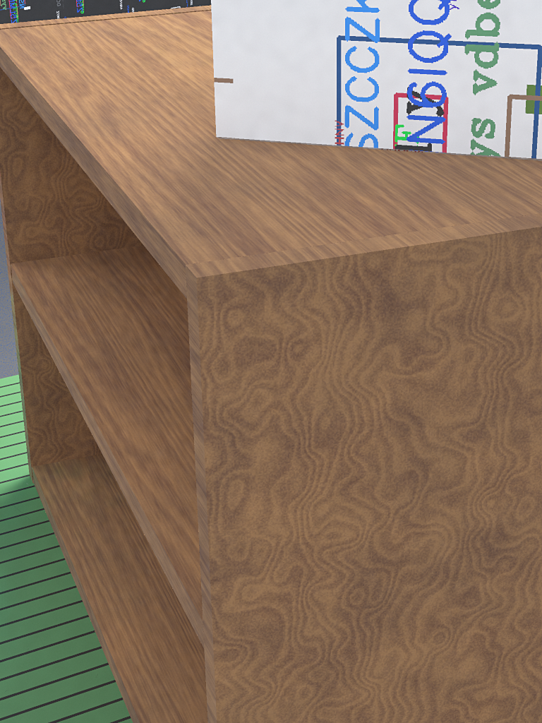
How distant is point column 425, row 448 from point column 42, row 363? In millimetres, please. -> ~415 mm
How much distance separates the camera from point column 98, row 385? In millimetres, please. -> ~672 mm
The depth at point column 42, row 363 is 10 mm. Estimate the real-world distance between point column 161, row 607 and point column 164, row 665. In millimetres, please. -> ~49 mm
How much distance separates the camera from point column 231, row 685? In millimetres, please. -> ~497 mm
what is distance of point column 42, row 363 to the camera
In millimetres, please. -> 10 mm can't be right. It looks like about 853 mm.
